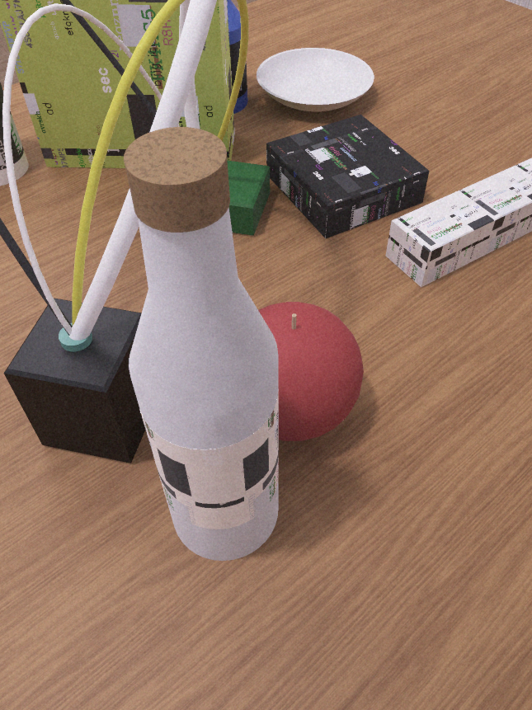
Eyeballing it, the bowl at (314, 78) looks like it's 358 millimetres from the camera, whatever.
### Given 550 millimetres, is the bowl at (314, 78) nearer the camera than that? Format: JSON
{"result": false}

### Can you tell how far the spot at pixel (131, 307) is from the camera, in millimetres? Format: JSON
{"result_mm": 464}

